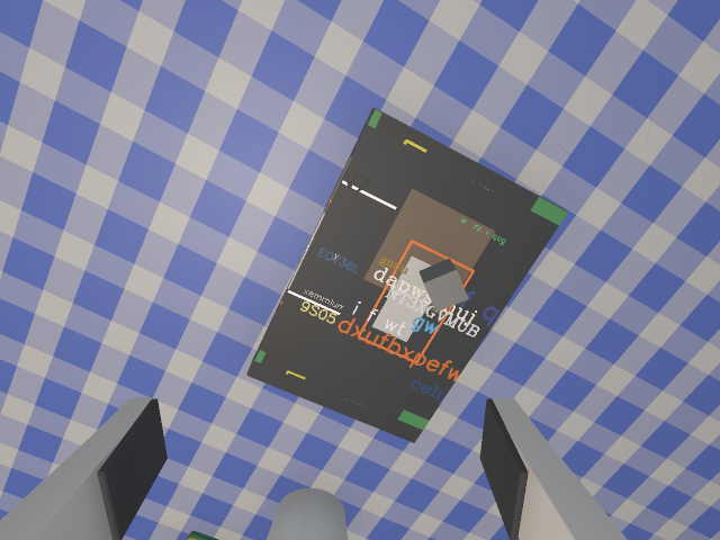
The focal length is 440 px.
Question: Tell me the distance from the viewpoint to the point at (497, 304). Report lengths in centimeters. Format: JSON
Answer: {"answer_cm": 30.5}

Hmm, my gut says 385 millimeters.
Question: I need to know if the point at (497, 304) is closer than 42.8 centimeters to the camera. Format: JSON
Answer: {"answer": true}

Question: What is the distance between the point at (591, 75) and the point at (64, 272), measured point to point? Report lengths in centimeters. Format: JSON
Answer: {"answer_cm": 38.2}

